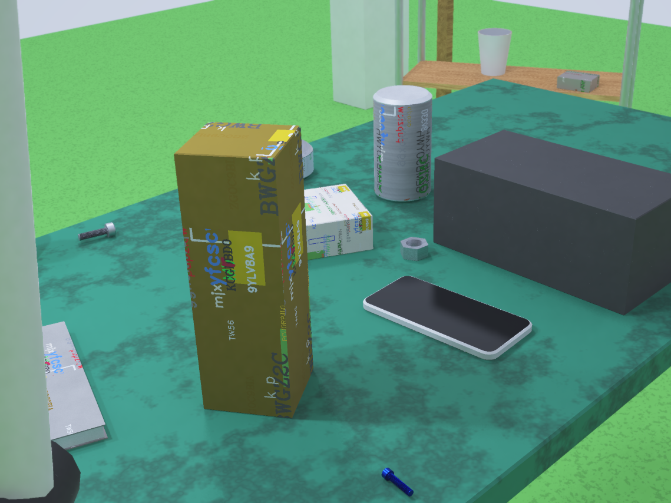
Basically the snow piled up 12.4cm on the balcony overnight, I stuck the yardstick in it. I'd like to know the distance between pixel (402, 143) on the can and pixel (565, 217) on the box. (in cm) Around 25.1cm
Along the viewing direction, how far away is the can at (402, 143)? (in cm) Around 101.3cm
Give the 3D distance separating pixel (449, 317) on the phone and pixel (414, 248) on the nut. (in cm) Around 12.8cm
